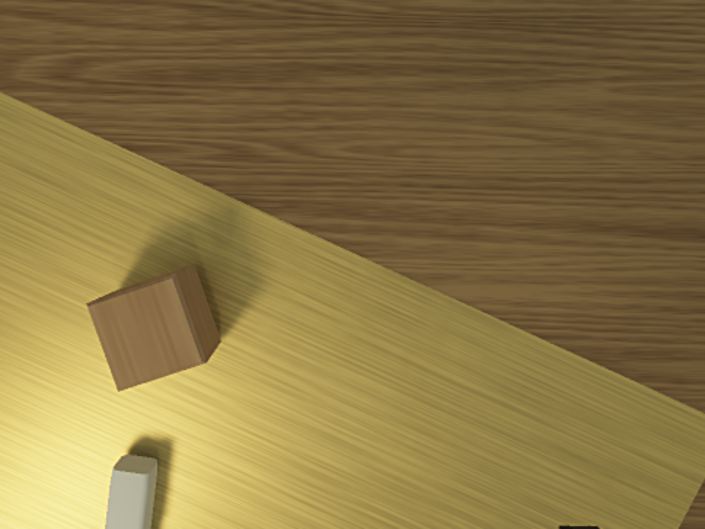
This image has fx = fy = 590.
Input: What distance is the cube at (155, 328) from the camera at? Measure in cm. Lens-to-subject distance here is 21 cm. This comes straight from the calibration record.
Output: 21 centimetres
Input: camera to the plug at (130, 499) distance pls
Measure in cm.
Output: 23.6 centimetres
